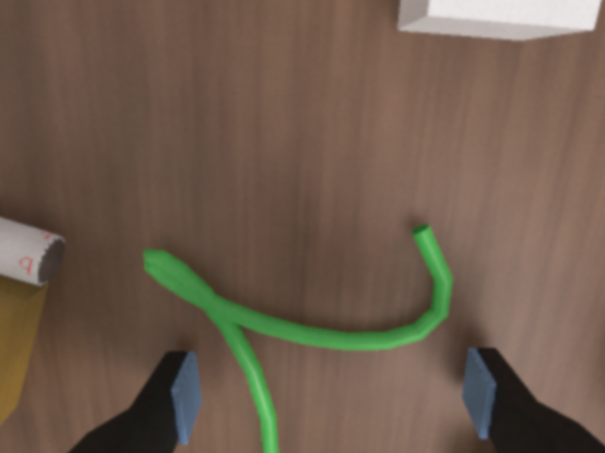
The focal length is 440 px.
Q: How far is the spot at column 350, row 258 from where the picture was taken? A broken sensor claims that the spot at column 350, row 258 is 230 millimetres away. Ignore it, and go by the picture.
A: approx. 133 millimetres
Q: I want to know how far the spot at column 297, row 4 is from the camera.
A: approx. 111 millimetres
